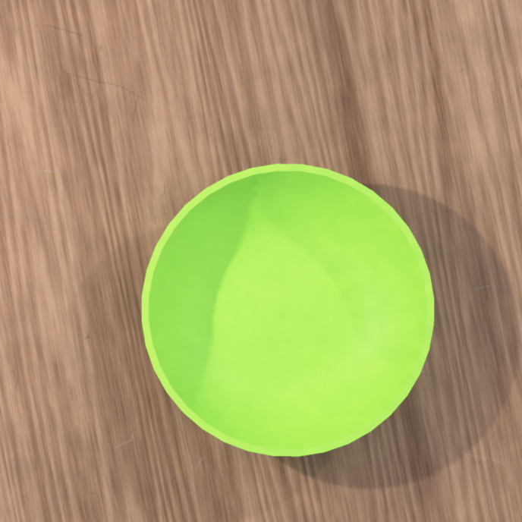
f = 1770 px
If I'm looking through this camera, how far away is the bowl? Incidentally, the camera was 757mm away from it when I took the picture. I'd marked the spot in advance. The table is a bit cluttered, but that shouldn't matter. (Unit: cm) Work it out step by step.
Distance from the camera ≈ 75.7 cm (your figure)
Answer: 75.7 cm
